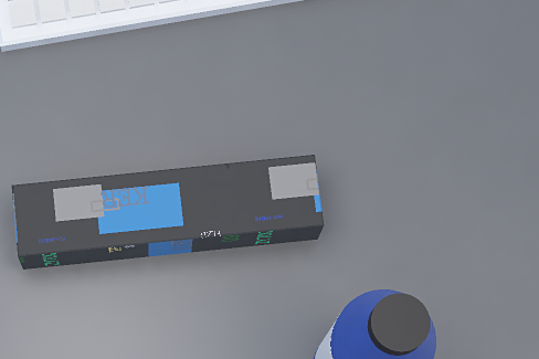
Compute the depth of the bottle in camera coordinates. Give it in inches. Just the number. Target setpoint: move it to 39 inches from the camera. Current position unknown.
31.7
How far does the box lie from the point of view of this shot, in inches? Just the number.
36.9
